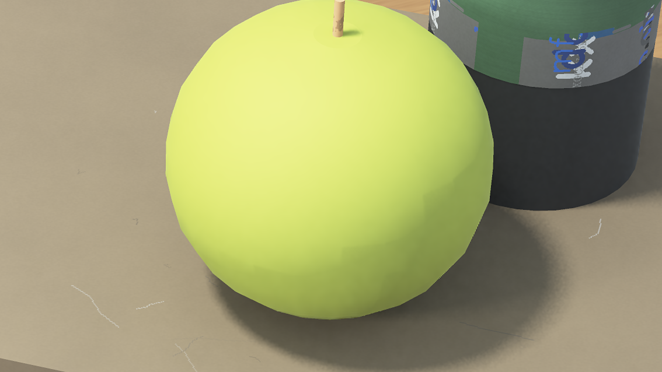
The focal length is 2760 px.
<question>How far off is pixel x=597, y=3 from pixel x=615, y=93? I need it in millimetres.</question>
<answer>About 32 mm.</answer>
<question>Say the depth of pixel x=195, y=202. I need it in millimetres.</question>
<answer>About 660 mm.</answer>
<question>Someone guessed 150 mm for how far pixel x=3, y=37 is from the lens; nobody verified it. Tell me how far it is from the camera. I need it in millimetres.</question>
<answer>About 780 mm.</answer>
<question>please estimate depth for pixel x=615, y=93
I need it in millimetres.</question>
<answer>About 714 mm.</answer>
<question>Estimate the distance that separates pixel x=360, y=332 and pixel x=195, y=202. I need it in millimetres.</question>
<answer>About 58 mm.</answer>
